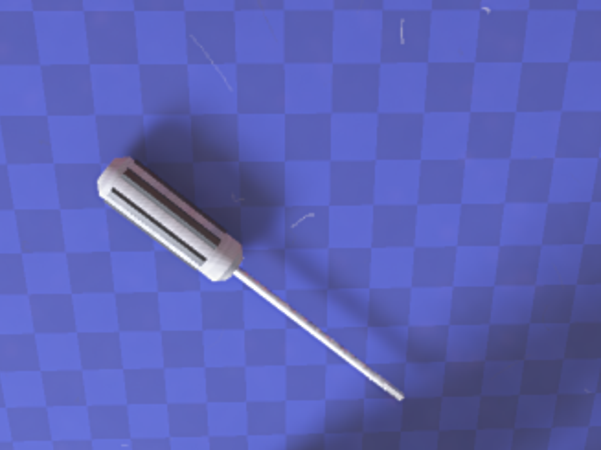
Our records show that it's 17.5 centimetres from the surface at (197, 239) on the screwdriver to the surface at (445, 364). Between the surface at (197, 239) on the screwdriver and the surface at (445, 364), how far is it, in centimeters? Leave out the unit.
17.5
